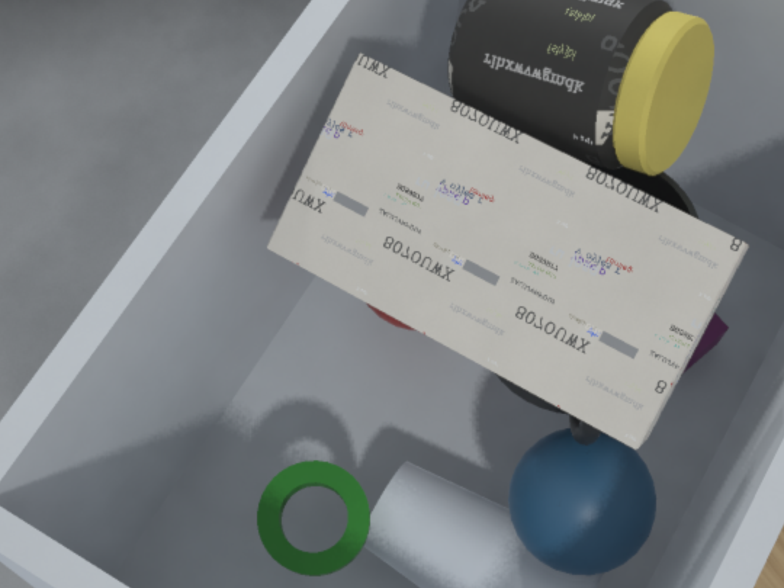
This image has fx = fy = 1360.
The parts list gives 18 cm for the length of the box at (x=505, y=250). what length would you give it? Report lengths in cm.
18 cm
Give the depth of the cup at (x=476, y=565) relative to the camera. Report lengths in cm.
66 cm
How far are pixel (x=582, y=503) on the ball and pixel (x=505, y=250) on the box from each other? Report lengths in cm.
13 cm
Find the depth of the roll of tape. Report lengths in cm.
66 cm
